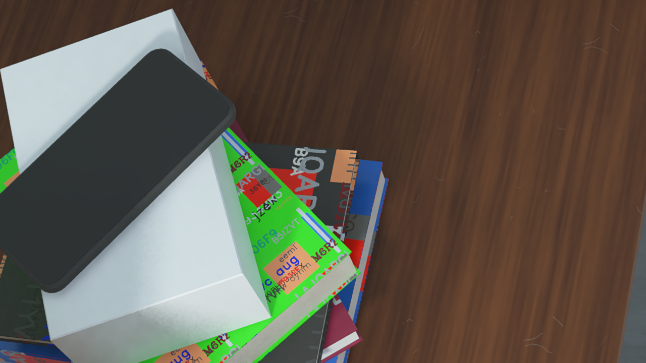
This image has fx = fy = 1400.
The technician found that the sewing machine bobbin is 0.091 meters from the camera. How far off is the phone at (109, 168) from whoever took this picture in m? roughly 0.768 meters
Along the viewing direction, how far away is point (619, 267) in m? roughly 0.85 meters
